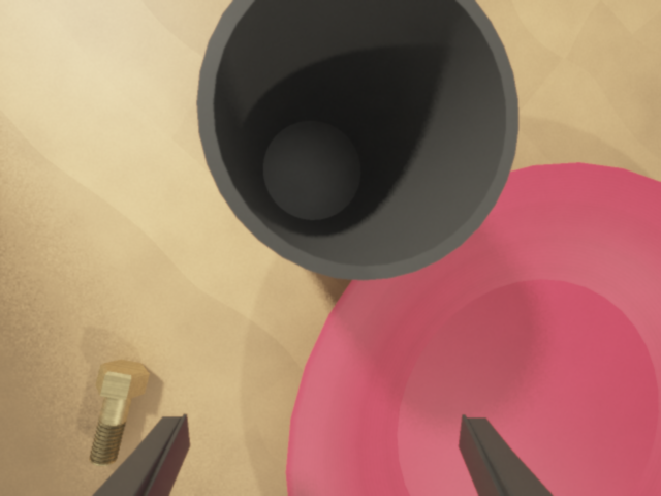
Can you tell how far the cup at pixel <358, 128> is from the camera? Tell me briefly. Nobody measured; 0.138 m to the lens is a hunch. Roughly 0.157 m.
